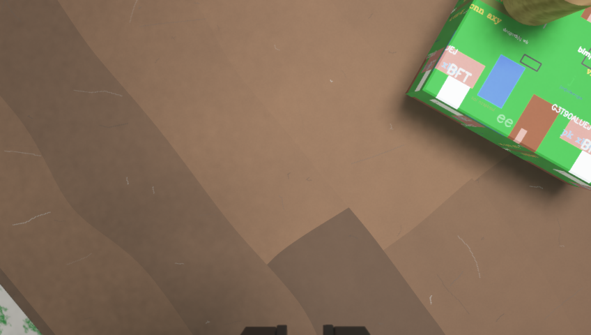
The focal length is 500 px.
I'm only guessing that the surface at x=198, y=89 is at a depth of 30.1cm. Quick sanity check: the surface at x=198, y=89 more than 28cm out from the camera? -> no
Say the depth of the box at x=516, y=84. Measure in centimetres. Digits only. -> 19.6
